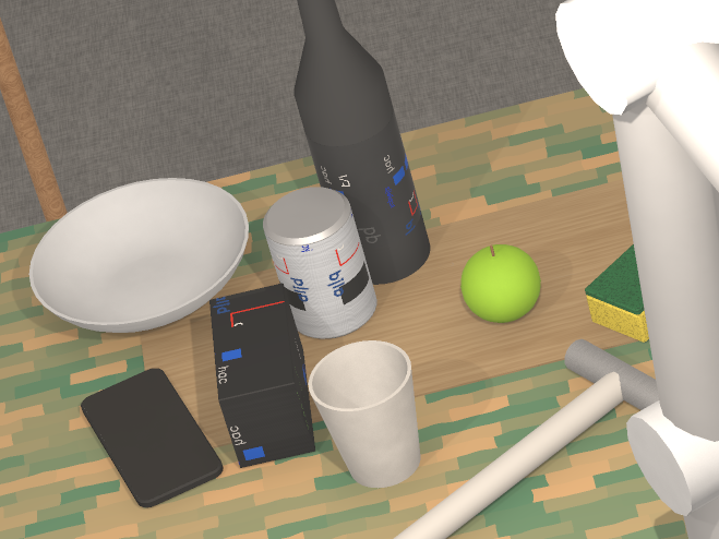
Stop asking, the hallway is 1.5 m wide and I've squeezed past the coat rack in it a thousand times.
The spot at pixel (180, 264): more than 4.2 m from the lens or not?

No.

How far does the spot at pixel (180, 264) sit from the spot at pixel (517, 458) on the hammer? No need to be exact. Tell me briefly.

It comes to 0.4 m.

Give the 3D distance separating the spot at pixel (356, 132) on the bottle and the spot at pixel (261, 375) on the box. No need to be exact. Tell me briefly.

Roughly 0.2 m.

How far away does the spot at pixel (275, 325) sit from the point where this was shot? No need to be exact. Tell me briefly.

3.1 m.

